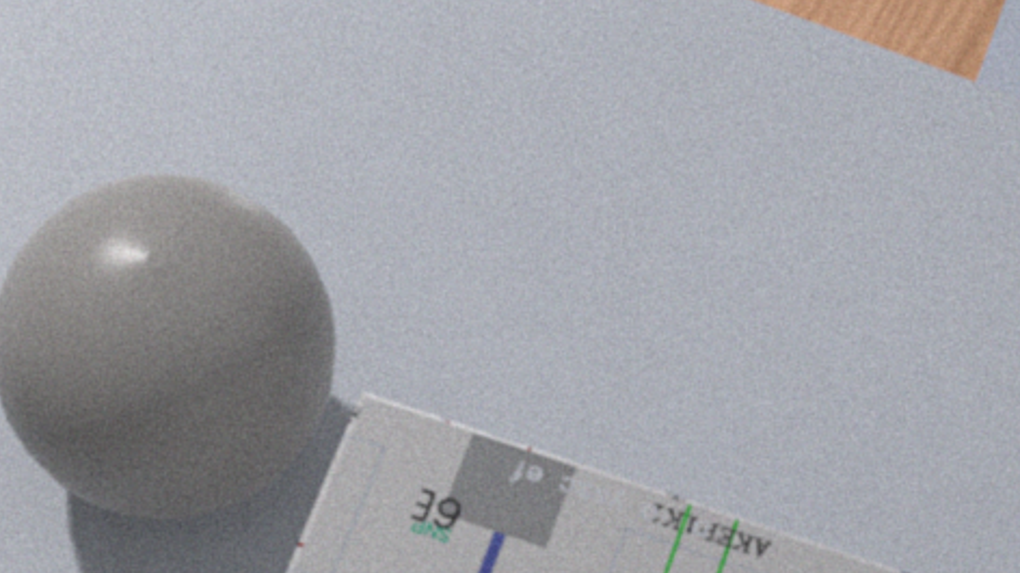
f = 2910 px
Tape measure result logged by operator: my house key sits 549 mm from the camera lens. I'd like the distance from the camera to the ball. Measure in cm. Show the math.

Real span ≈ 4.5 cm
Opposite edges: (9, 423), (316, 269)
Span in the image = √((316 - 9)² + (423 - 269)²) = 343 px
Distance = focal length × real span / span in the image = 2910 × 4.5 / 343 = 38.2 cm
